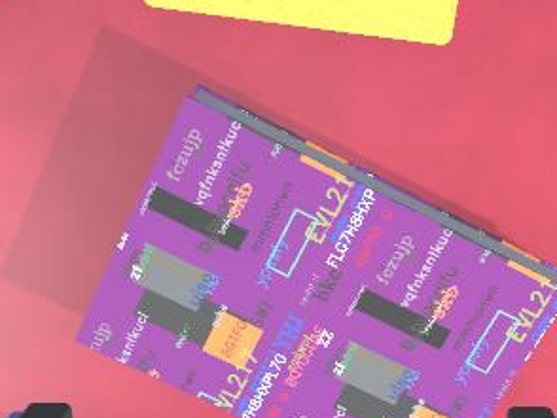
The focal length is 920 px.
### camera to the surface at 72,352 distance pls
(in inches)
I'd estimate 16.5 inches.

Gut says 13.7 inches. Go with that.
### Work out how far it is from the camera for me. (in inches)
The depth is 16.5 inches.

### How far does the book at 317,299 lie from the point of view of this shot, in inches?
14.7 inches or so.

